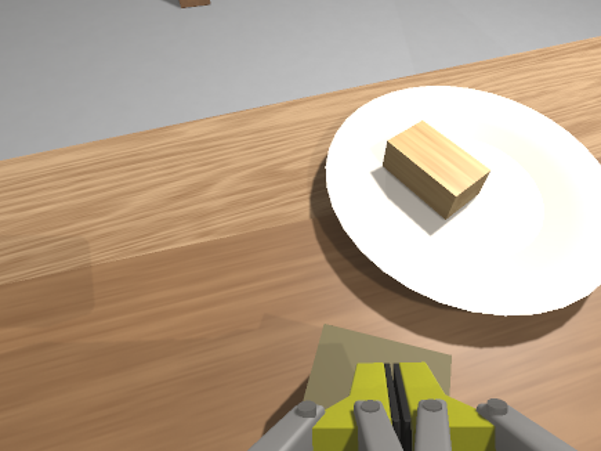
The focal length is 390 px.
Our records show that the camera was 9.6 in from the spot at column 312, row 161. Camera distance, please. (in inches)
9.6 in.

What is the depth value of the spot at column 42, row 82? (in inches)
51.7 in.

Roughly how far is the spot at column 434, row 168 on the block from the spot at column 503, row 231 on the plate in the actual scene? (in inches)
2.1 in.

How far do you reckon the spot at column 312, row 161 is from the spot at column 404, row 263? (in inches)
3.7 in.

